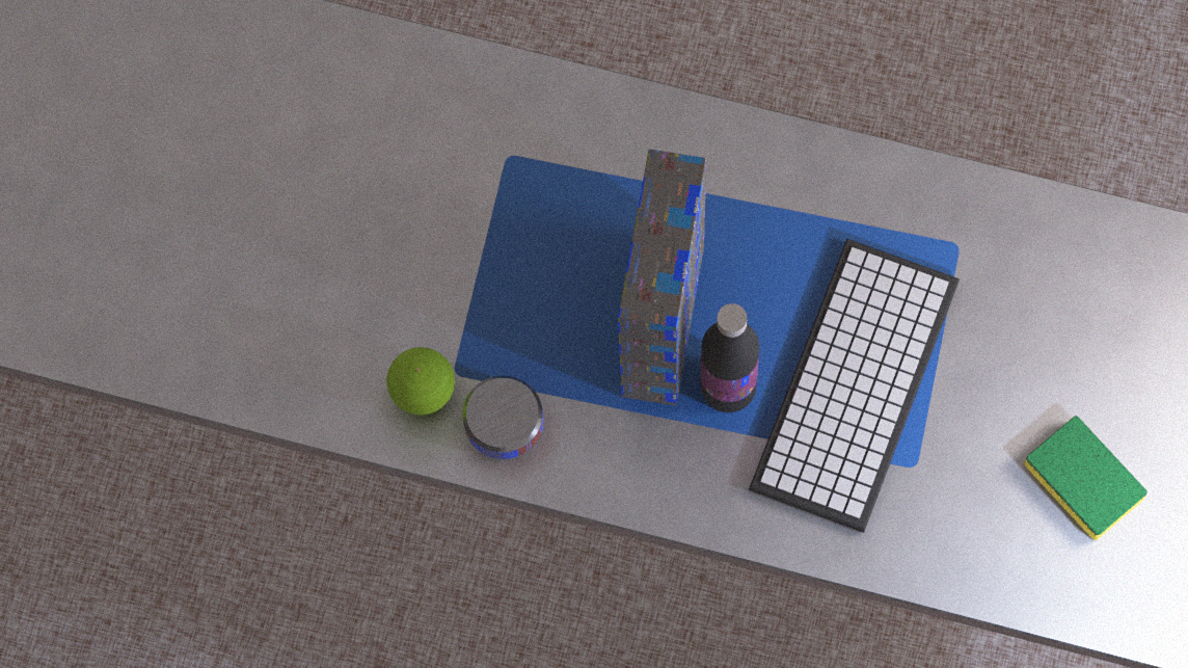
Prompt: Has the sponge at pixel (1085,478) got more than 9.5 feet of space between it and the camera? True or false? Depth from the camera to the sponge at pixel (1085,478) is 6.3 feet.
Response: false

